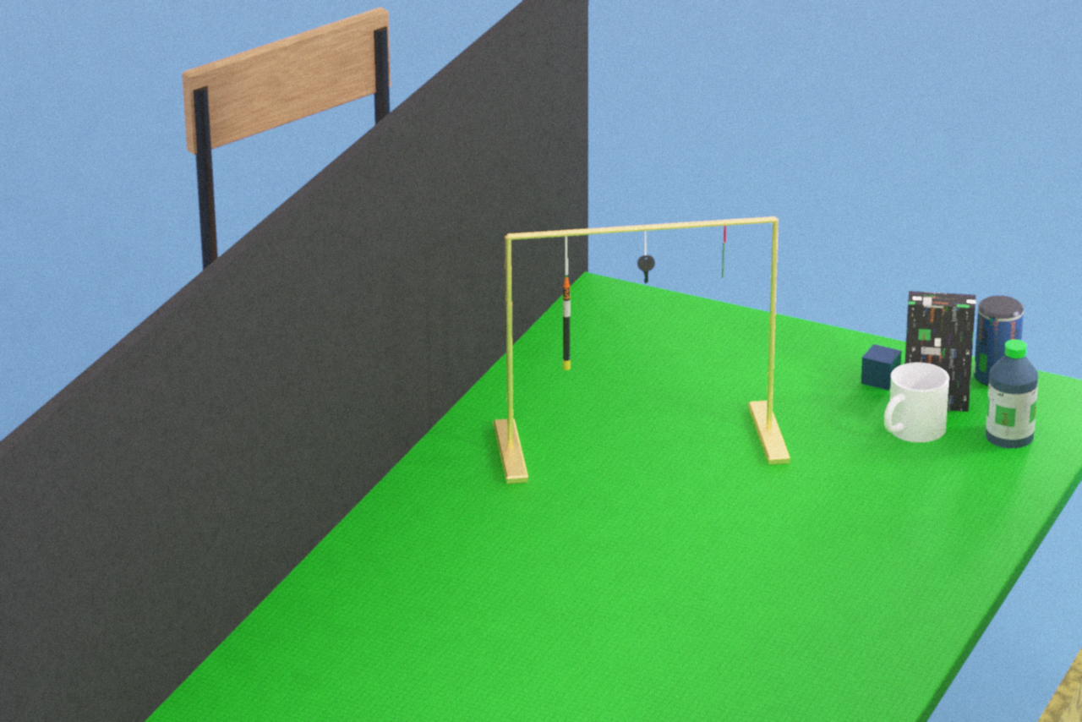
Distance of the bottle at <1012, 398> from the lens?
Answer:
4.79 metres.
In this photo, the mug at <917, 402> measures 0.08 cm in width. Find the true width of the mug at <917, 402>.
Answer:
0.08 cm can't be right. It looks like about 0.08 metres.
